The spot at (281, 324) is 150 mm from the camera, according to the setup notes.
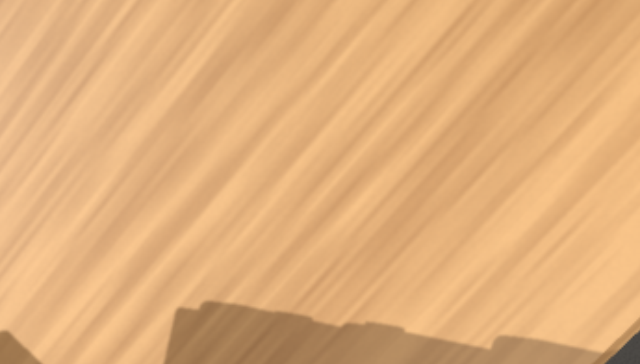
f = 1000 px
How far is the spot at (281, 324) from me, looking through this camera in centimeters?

15 centimetres

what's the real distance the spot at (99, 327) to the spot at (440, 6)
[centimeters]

~6.9 centimetres

